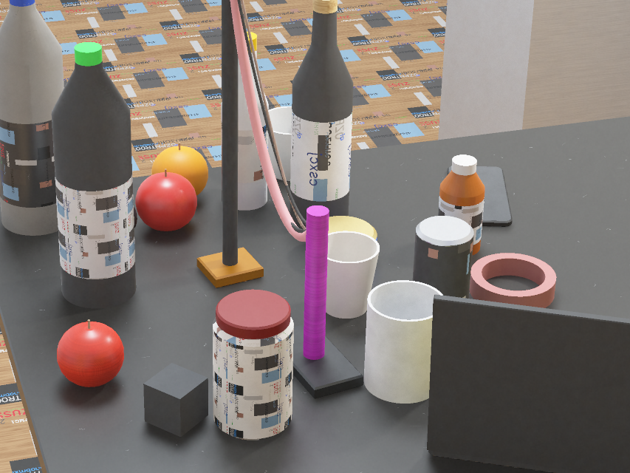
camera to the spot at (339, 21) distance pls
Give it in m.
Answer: 4.78
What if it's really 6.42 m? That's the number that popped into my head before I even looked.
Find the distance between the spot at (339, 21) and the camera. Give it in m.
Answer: 4.78
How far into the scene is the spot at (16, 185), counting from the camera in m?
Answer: 2.08
